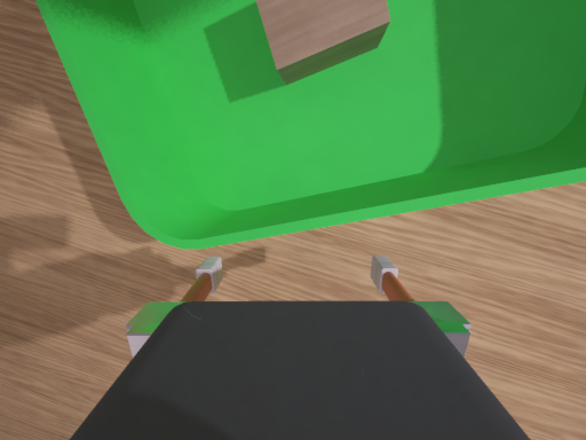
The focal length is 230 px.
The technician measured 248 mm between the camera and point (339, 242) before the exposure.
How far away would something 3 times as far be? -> Going by the figure you gave, it's 744 mm.
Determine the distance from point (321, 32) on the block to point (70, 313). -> I get 468 mm.
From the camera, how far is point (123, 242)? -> 288 mm from the camera.
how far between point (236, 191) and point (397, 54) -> It comes to 188 mm.
